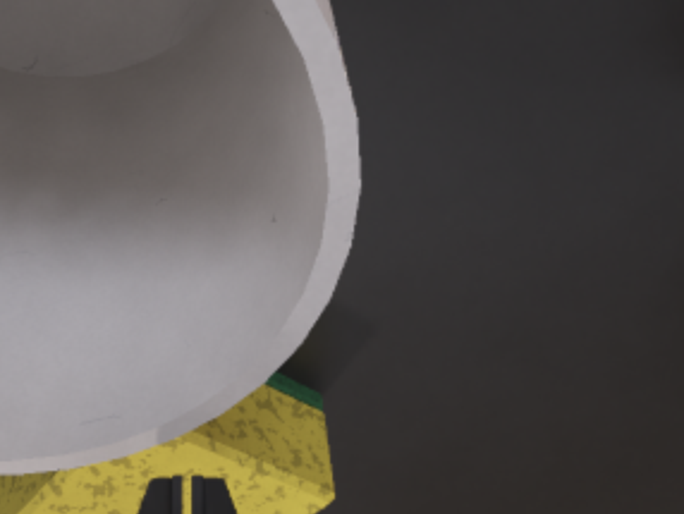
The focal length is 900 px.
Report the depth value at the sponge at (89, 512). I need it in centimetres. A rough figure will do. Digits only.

23

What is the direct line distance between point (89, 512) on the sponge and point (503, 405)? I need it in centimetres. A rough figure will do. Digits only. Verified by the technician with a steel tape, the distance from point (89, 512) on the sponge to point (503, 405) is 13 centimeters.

13

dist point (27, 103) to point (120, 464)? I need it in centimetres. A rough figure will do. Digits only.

10

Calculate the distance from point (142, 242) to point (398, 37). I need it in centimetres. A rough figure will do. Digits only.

8

